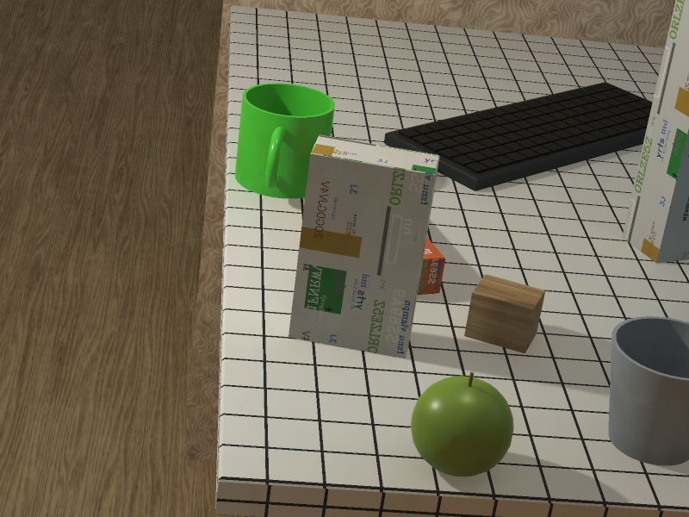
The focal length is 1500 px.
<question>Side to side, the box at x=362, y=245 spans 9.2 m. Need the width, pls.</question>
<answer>It looks closer to 9.2 cm, so I'd double-check that 9.2 m.</answer>
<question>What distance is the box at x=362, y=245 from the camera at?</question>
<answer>Depth: 111.7 cm.</answer>
